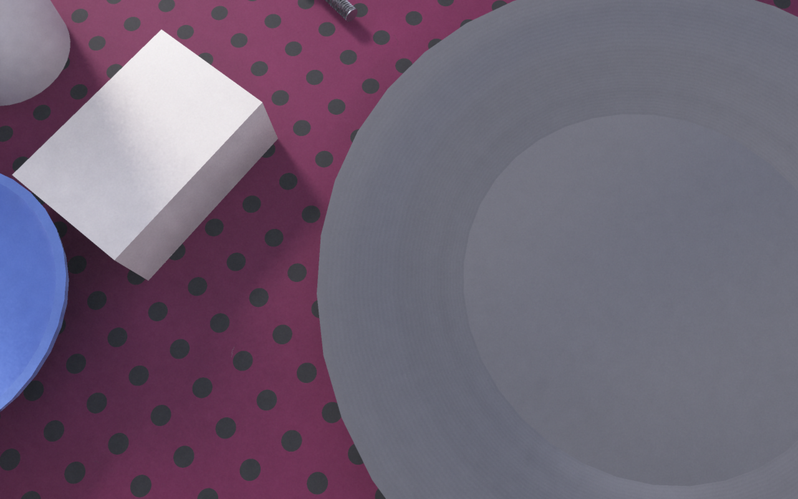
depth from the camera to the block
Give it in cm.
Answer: 19.9cm
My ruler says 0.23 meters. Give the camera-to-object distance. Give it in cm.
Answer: 23cm
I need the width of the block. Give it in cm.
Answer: 7.9cm
